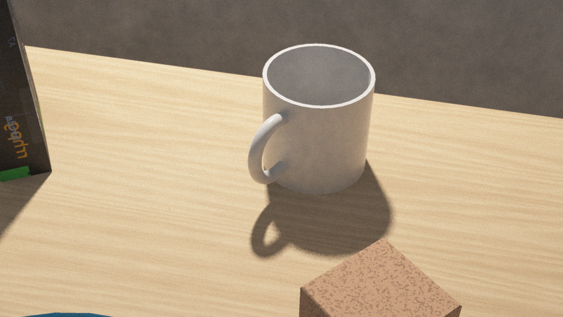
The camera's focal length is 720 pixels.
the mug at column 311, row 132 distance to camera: 51cm
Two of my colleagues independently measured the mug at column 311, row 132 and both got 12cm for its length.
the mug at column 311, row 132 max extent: 12cm
